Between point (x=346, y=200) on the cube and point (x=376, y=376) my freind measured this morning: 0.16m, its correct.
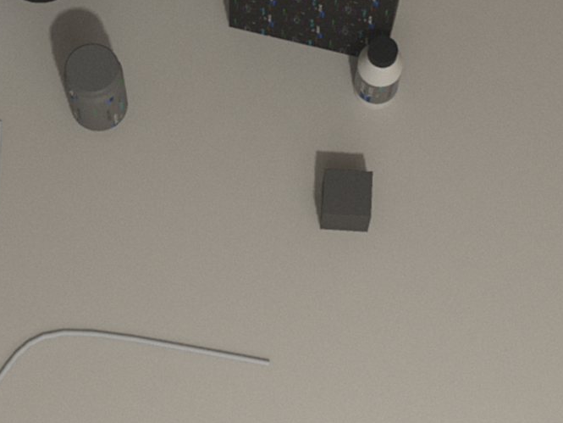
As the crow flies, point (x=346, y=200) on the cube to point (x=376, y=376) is 0.16m.
